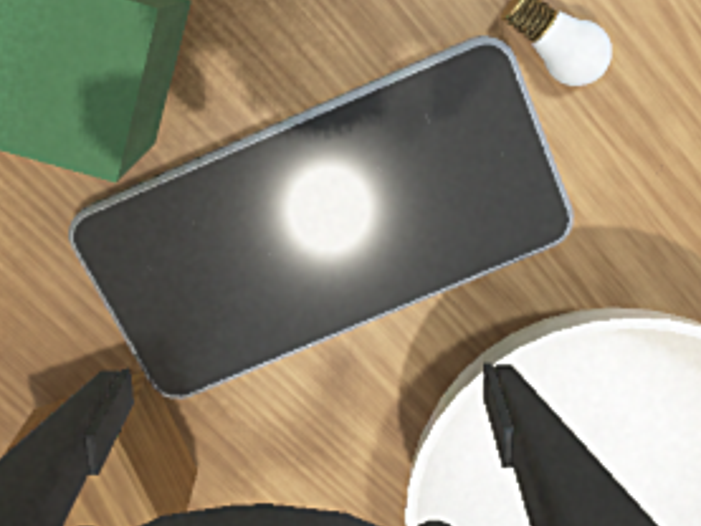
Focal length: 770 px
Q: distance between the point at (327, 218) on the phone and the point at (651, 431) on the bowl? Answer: 0.139 meters.
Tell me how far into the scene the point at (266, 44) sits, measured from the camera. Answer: 0.229 meters.
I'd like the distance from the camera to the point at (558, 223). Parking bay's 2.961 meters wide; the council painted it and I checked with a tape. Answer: 0.244 meters.
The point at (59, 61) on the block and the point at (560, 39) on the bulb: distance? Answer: 0.135 meters.
